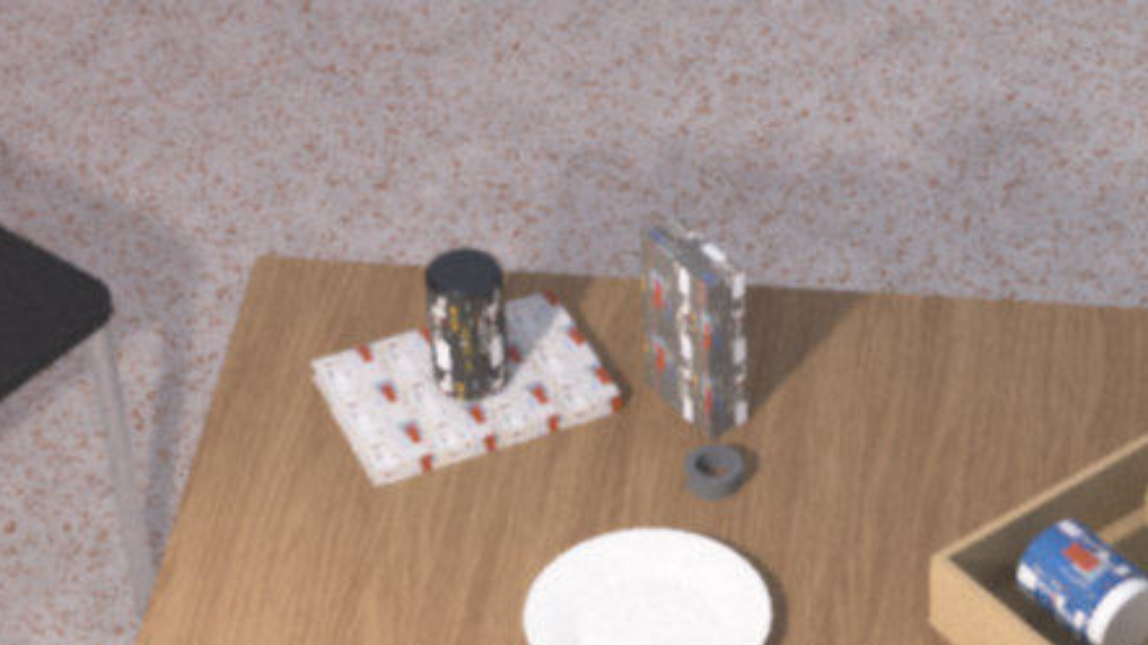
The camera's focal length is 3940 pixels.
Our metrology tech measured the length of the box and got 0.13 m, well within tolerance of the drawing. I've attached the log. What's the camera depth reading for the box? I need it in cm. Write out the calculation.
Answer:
True size = 13.0 cm (as stated)
Edges: (690, 228), (698, 425)
Size in pixels = √((698 − 690)² + (425 − 228)²) = 197 px
Depth = focal length × true size / size in pixels = 3940 × 13.0 / 197 = 260.0 cm
